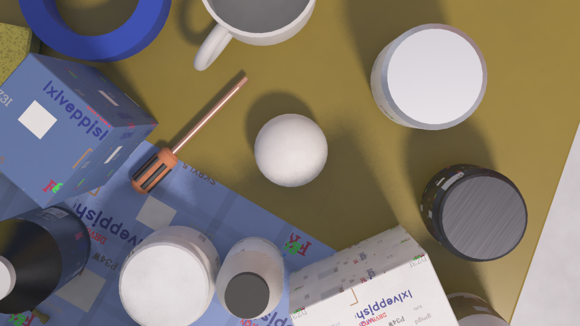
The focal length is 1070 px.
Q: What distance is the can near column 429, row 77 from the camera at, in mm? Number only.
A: 737
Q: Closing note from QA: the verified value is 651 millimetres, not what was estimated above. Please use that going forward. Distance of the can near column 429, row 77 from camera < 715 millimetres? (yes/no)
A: yes
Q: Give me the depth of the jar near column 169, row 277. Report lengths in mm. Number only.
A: 671
